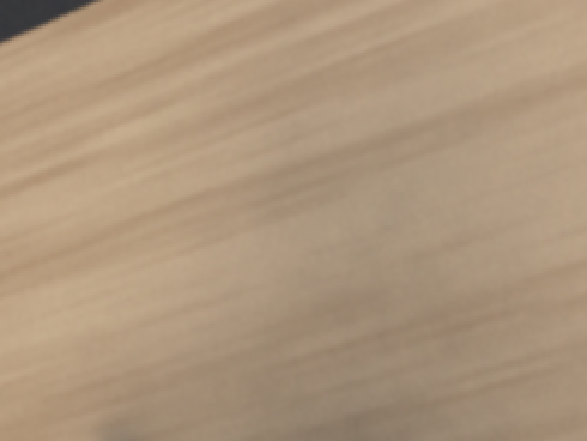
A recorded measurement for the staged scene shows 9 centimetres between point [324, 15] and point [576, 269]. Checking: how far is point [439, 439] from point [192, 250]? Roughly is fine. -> A string stretched from point [439, 439] to point [192, 250] would measure 8 centimetres.
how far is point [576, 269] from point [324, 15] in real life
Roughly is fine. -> The direct distance between point [324, 15] and point [576, 269] works out to 9 centimetres.
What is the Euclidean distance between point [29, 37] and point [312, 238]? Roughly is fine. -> Measured in 3D, the distance from point [29, 37] to point [312, 238] is 11 centimetres.
